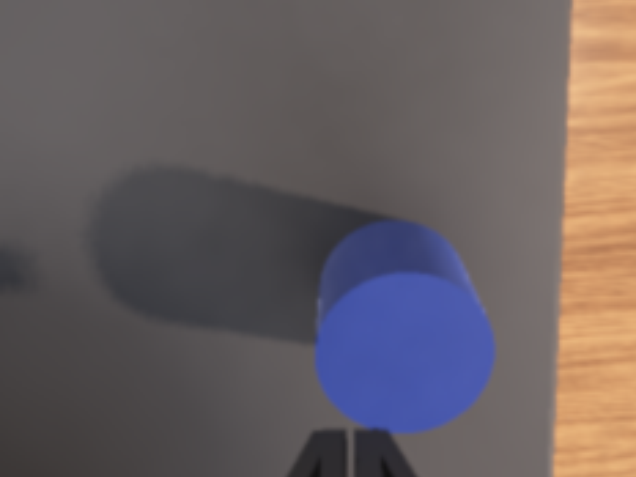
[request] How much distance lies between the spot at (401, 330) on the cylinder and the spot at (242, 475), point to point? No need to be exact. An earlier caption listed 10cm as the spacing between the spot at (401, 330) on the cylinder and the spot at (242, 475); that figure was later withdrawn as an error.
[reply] ~7cm
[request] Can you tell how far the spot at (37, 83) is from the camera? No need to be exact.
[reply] ~14cm
